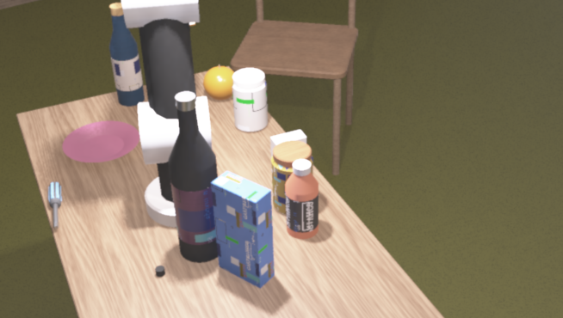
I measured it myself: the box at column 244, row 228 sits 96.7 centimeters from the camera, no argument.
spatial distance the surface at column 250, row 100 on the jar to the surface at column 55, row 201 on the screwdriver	36.1 centimeters
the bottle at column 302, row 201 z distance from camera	105.2 centimeters
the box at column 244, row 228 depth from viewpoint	96.7 centimeters
